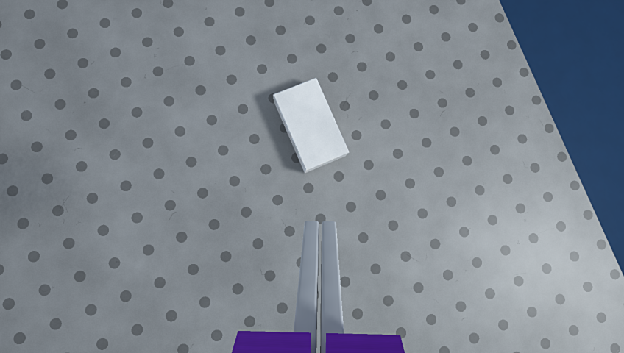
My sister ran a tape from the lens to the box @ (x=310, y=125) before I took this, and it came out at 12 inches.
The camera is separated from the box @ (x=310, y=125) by 12 inches.
